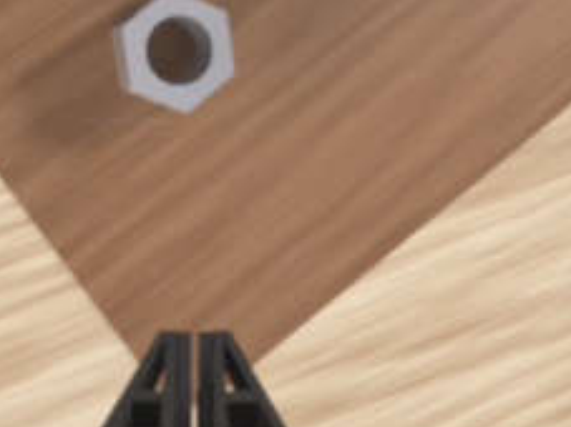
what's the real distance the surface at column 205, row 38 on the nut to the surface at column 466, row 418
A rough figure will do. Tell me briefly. Somewhere around 11 centimeters.
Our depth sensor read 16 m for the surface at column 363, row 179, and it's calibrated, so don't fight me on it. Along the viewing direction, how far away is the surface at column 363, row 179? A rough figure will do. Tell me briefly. That 16 m doesn't fit this picture. I'd estimate 16 centimeters.
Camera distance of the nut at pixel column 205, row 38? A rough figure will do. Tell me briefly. Roughly 14 centimeters from the viewpoint.
